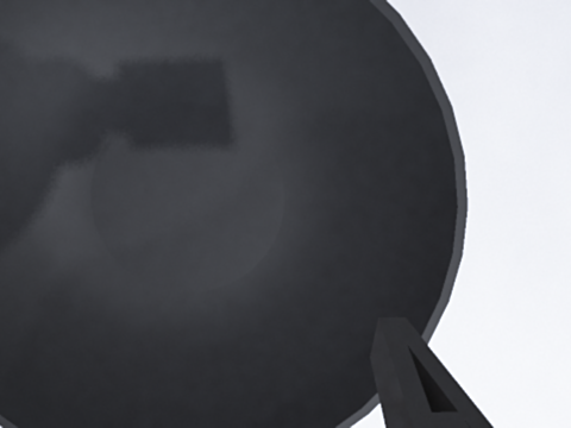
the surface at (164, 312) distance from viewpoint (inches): 7.6
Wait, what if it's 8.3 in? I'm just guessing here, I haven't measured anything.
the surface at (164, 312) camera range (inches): 7.6
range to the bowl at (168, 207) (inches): 7.3
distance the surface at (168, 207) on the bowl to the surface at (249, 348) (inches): 2.2
